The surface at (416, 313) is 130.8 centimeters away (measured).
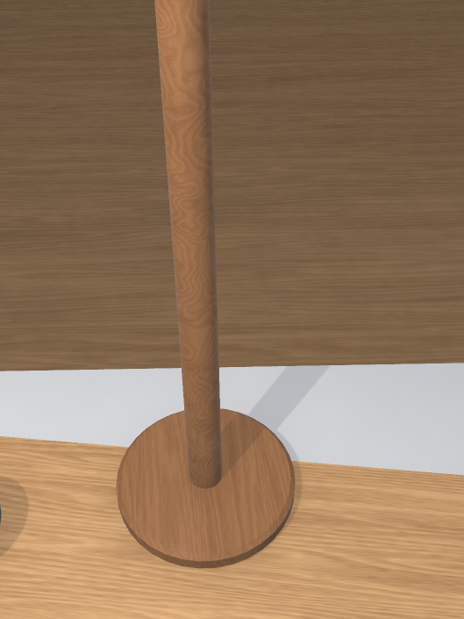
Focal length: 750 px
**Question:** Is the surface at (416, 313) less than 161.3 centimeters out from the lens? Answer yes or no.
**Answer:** Yes

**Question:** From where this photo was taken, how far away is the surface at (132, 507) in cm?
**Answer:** The depth is 34.5 centimeters.

